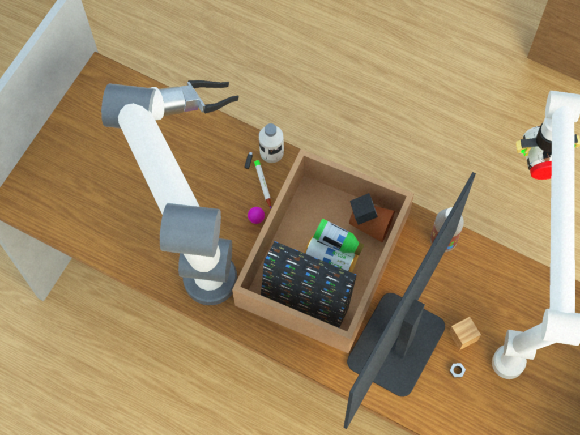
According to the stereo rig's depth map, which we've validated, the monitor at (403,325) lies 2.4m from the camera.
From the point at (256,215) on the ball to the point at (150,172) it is 0.43m.
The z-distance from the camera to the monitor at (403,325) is 2.4m.
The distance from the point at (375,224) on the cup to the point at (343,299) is 0.24m.
